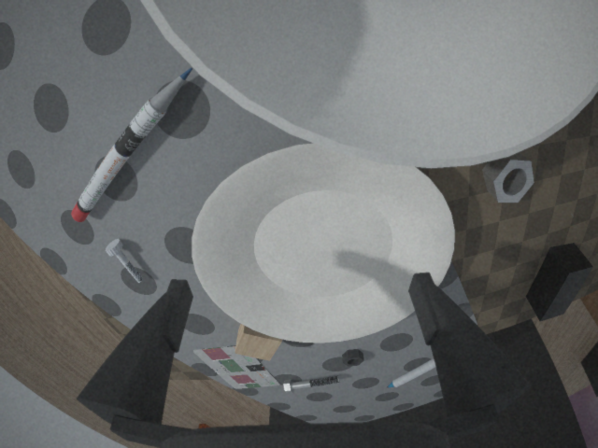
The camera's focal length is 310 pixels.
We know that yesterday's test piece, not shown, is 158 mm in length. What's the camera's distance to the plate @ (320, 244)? approx. 170 mm
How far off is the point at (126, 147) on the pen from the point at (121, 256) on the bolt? approx. 80 mm
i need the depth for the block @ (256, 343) approx. 201 mm
